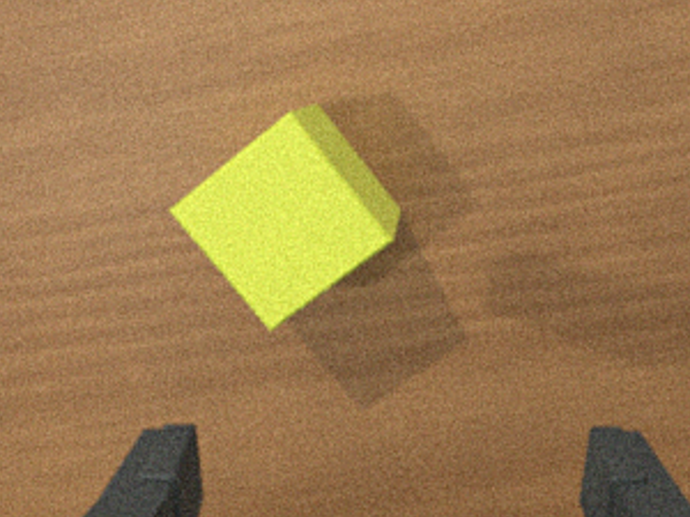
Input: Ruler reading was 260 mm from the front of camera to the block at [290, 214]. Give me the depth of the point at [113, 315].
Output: 349 mm
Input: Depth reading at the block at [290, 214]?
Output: 260 mm
